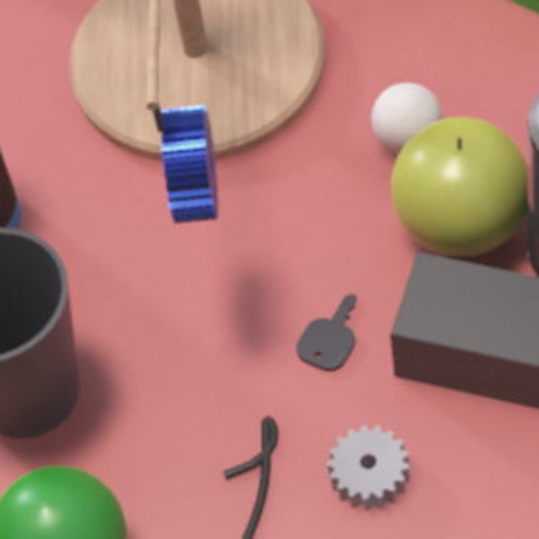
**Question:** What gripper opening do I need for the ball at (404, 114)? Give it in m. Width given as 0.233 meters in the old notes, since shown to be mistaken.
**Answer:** ~0.039 meters

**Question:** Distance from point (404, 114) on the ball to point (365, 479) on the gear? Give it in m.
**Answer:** ~0.212 meters

